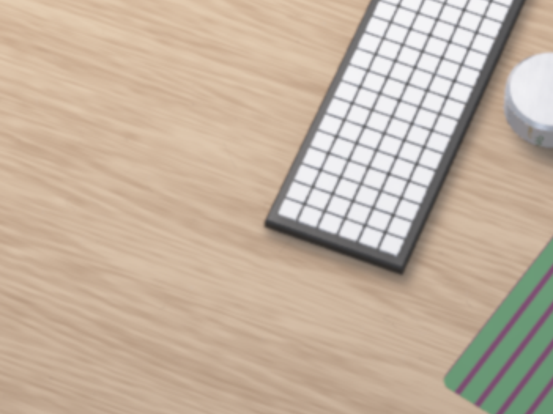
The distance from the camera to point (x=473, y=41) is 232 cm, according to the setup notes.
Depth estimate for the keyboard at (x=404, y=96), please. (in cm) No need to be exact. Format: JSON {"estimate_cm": 229}
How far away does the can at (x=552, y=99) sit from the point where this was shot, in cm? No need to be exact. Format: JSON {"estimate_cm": 227}
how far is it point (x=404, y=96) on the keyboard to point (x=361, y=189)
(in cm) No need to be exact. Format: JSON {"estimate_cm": 9}
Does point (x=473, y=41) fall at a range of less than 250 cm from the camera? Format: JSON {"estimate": true}
